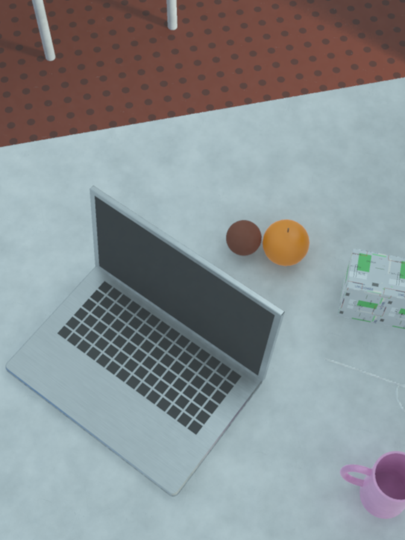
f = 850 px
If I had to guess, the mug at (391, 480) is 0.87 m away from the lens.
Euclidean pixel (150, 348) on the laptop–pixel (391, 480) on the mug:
0.395 m
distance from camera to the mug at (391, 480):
1.195 m
